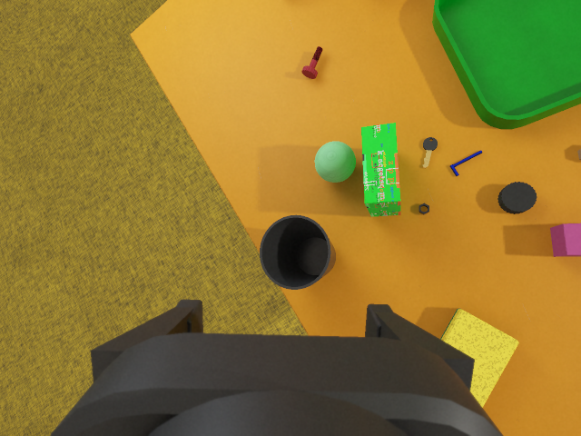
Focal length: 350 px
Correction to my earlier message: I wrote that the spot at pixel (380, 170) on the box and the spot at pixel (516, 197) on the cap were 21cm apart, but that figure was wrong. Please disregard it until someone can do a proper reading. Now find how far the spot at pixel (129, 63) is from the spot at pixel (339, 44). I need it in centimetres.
161.4
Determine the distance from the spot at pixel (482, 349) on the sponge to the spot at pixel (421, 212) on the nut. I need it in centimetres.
17.6
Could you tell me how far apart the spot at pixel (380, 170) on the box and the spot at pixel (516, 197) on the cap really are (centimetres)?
17.5
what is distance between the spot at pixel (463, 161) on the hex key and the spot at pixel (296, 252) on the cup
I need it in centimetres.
25.6
